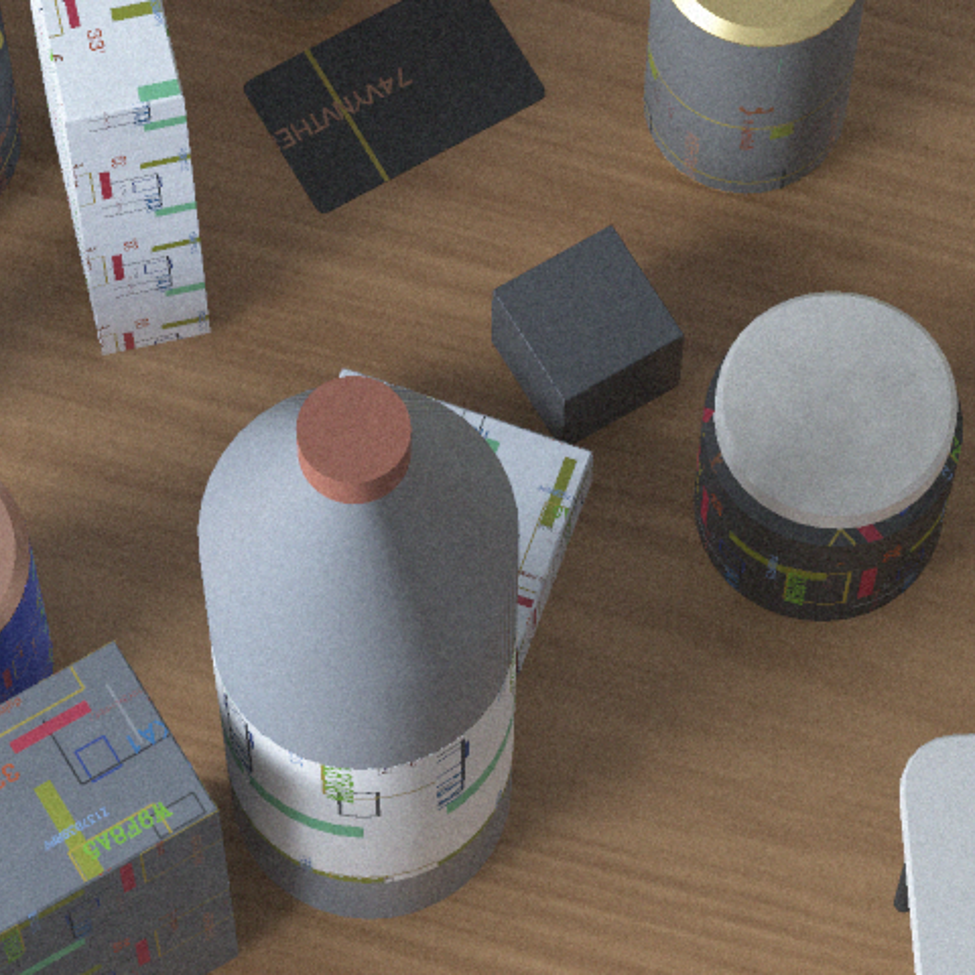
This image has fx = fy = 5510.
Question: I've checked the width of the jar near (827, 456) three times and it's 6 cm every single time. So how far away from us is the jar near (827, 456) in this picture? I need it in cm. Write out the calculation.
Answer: True size = 6.0 cm (from the question)
Opposite edges: (701, 426), (952, 486)
Size in pixels = √((952 − 701)² + (486 − 426)²) = 258 px
Depth = focal length × true size ÷ size in pixels = 5510 × 6.0 ÷ 258 = 128.1 cm
